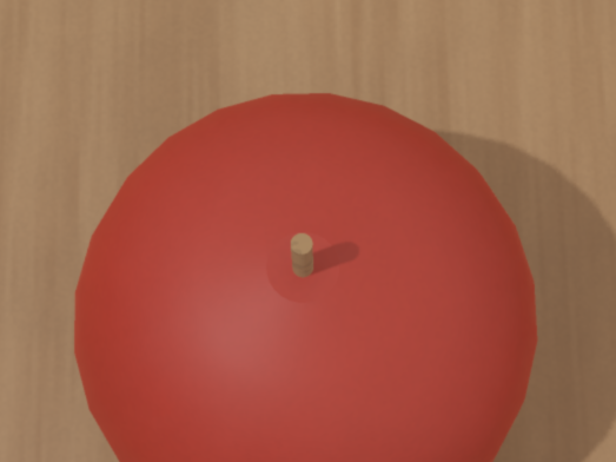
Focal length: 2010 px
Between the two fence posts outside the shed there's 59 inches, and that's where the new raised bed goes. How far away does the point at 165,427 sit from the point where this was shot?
9.6 inches.
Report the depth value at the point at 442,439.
Somewhere near 9.6 inches.
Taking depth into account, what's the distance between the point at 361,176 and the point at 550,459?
They're about 2.6 inches apart.
